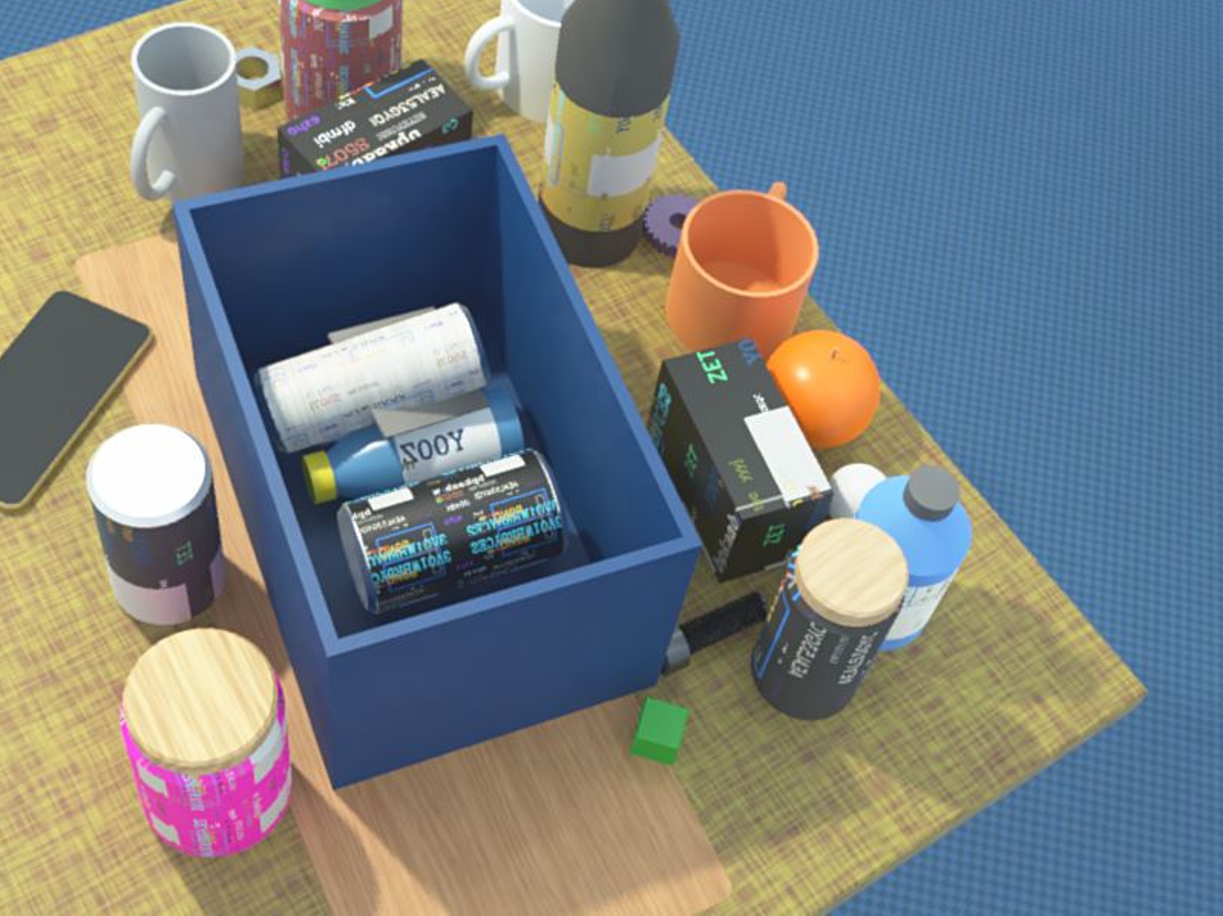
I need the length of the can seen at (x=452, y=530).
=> ~12.6cm
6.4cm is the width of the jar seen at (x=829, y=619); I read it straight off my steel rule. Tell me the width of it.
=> 6.4cm
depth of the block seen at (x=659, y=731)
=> ~99.4cm
